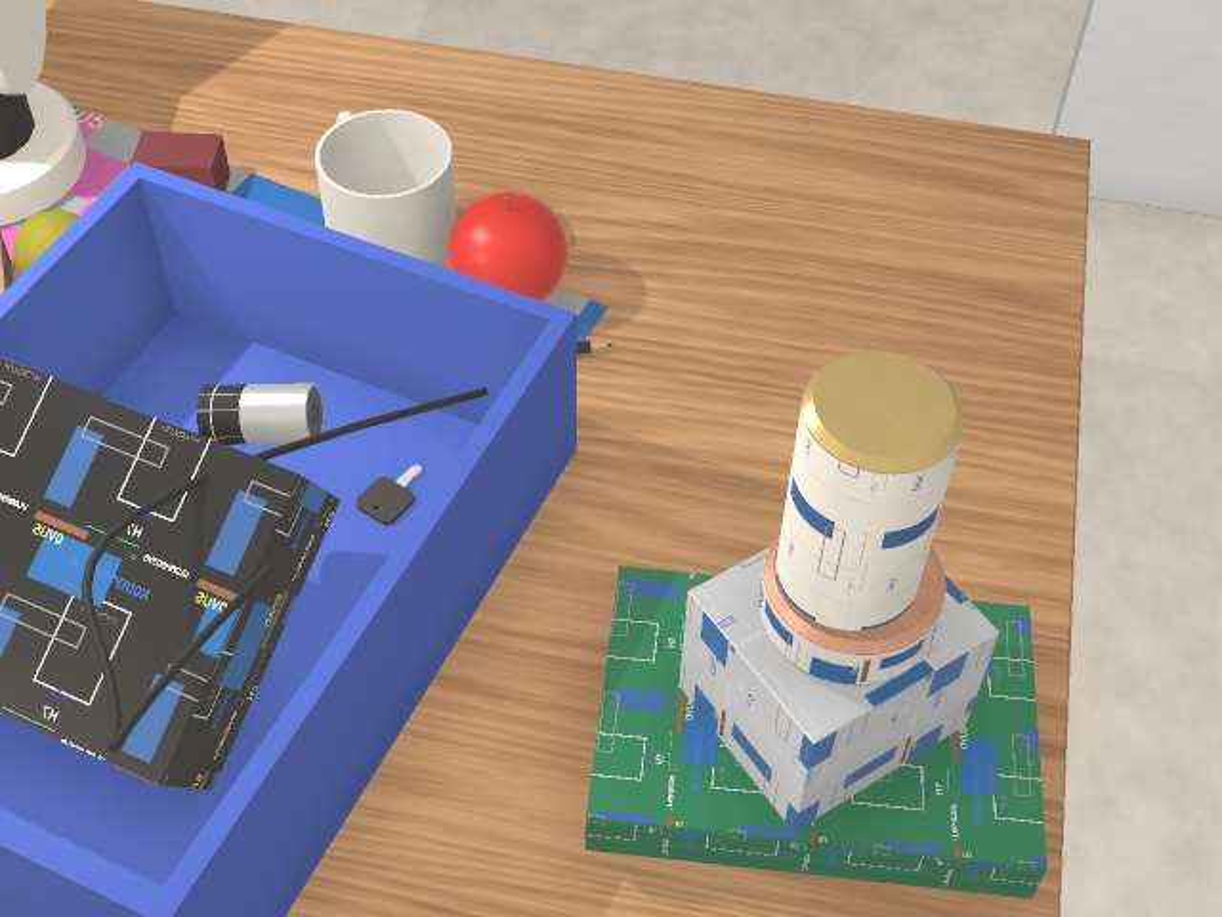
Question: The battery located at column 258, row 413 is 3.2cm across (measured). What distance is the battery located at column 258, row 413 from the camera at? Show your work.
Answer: Physical size = 3.2 cm, as given
Opposite edges: (259, 384), (259, 444)
Size in pixels = 444 - 384 = 60 px
Focal length ~ 1610 px
Depth = focal length * physical size / size in pixels = 1610 * 3.2 / 60 = 85.9 cm
